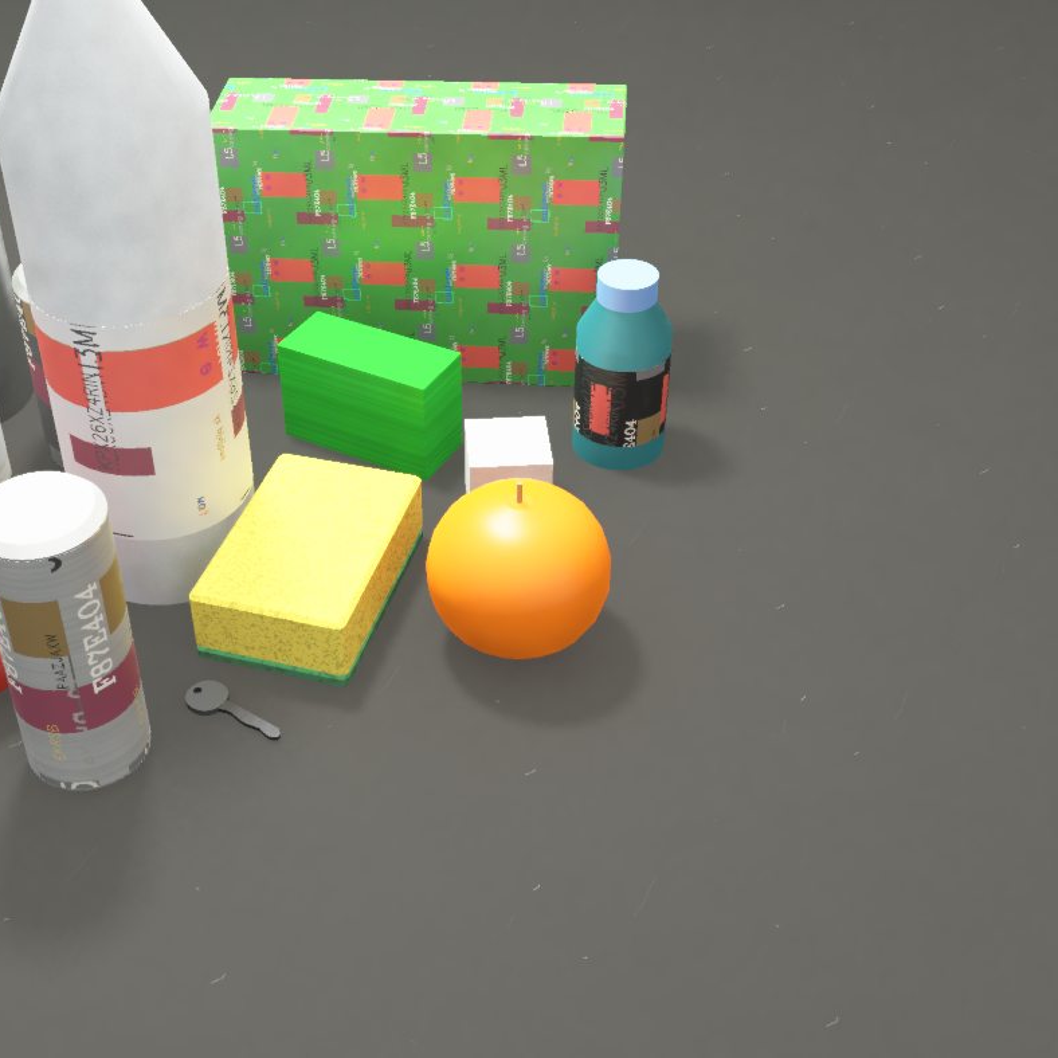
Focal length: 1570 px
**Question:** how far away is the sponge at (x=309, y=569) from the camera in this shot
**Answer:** Roughly 71.1 cm.

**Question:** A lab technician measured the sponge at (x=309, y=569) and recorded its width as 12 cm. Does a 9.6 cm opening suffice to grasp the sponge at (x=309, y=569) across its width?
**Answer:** No.

